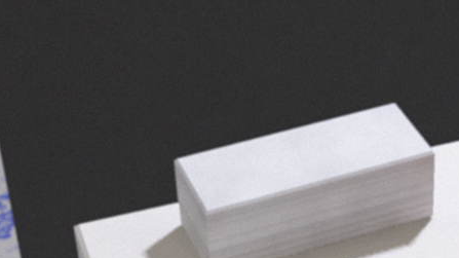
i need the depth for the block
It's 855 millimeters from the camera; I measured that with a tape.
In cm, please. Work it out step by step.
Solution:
Distance from the camera = 85.5 cm (from the question)
So the depth is 85.5 cm.
